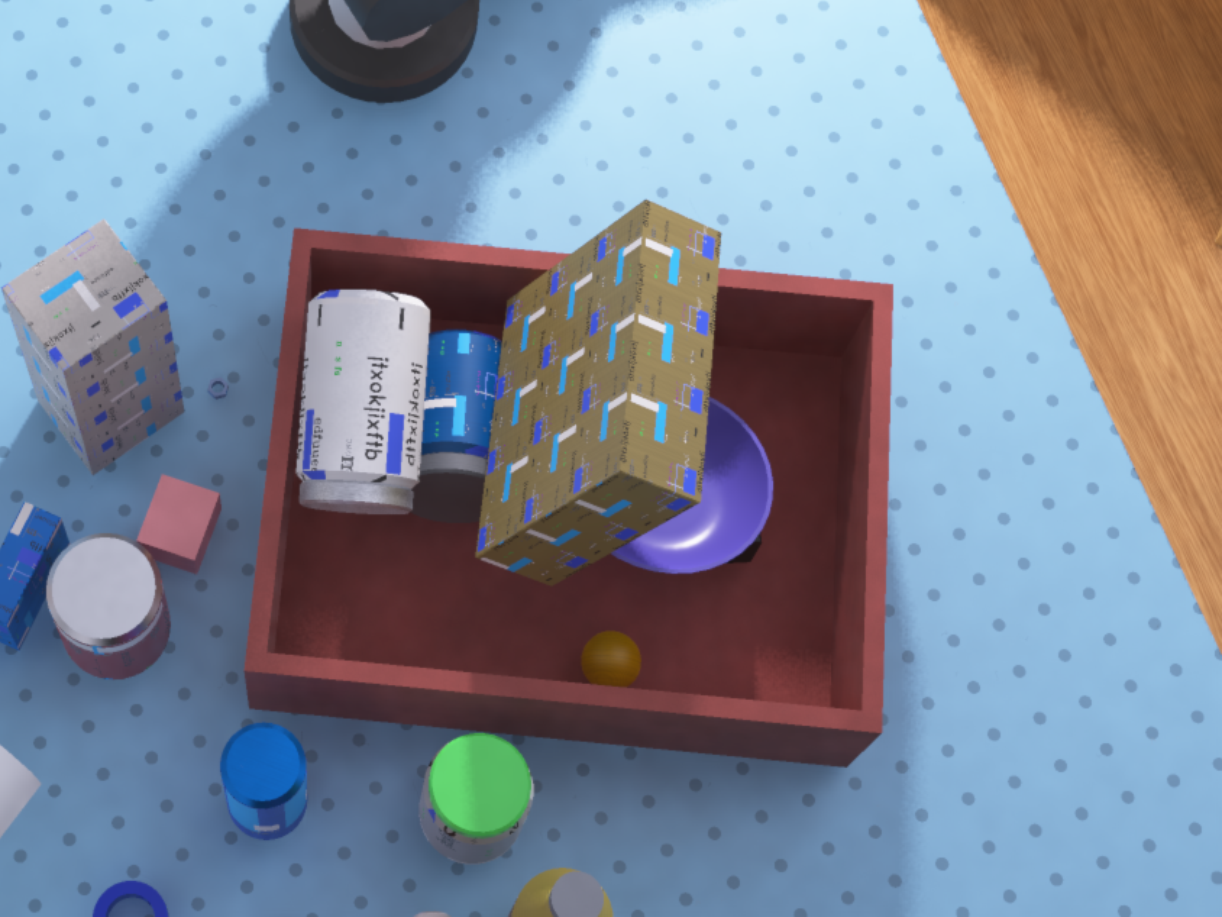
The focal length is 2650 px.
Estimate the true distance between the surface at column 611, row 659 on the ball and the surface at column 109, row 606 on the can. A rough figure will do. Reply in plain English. approx 33cm
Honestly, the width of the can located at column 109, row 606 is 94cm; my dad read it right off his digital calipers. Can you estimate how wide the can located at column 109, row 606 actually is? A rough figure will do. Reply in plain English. 94cm can't be right. It looks like about 7cm.
